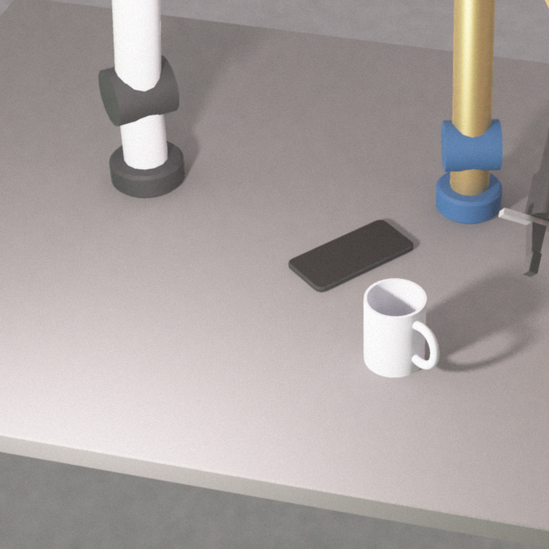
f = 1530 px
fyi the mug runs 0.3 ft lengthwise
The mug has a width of 0.2 ft.
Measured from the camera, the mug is 4.6 ft away.
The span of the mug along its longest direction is 0.3 ft.
